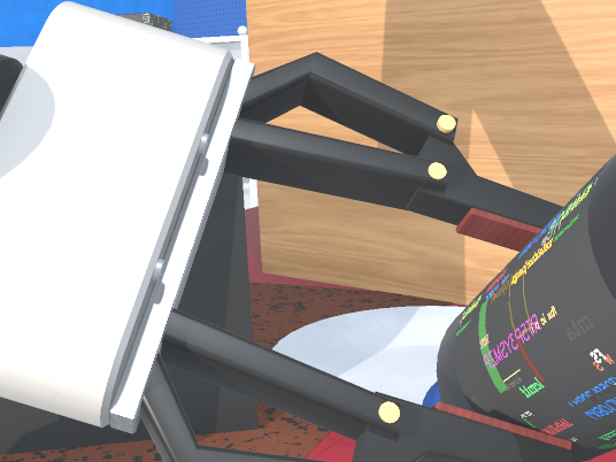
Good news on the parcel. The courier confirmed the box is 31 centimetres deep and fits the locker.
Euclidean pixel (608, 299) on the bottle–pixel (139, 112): 11 centimetres
